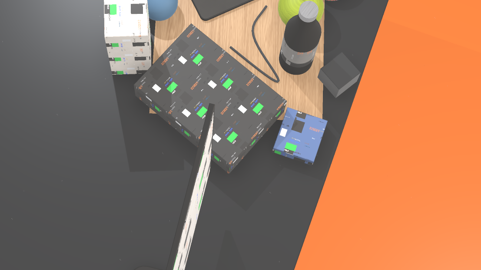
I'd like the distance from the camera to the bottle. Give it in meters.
1.83 m from the camera.

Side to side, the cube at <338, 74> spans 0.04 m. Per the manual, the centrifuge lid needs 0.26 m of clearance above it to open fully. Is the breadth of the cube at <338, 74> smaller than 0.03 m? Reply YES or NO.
NO

